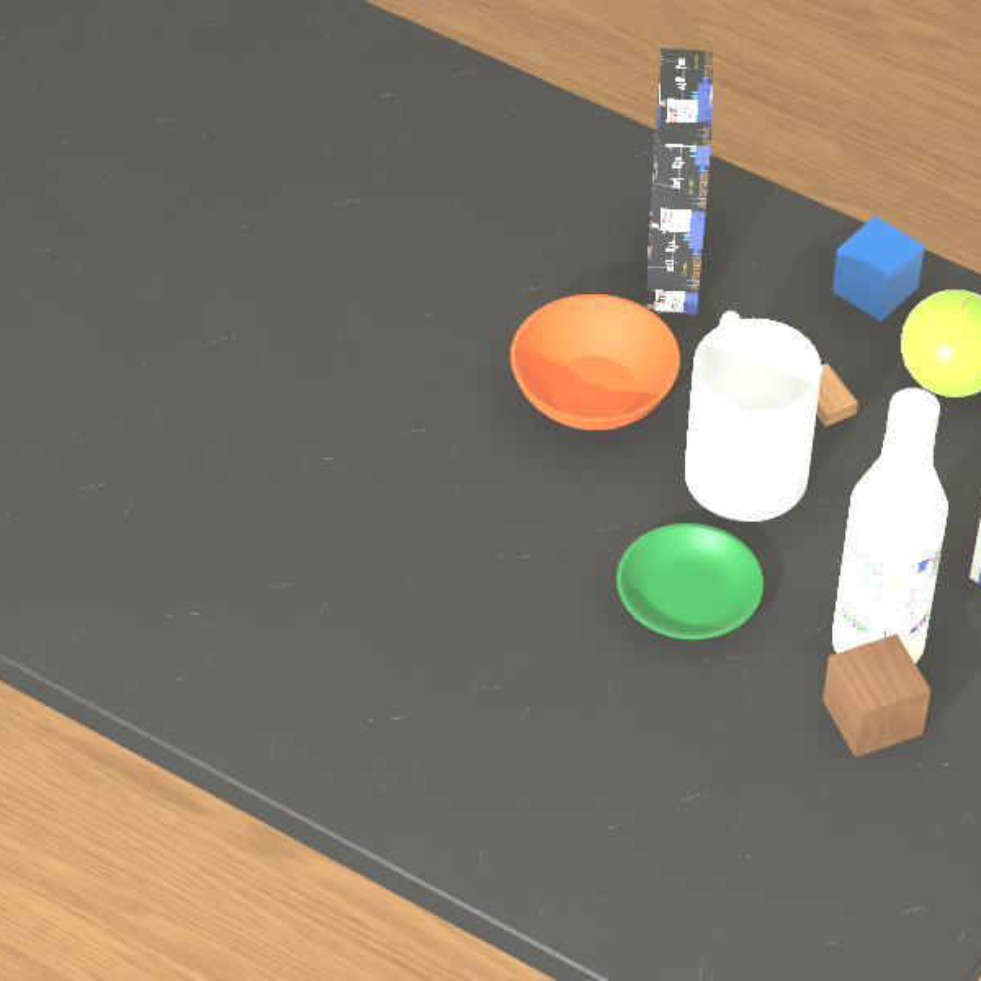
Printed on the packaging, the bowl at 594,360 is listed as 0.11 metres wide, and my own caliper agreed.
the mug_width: 0.08 metres
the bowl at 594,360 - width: 0.11 metres
